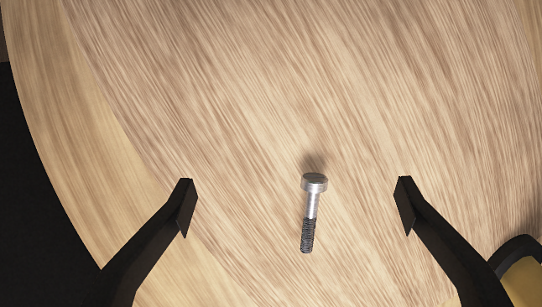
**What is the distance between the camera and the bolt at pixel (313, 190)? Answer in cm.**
18.8cm

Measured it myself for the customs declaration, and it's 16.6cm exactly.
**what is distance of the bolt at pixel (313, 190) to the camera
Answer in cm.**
16.6cm

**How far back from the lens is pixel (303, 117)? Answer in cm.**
17cm

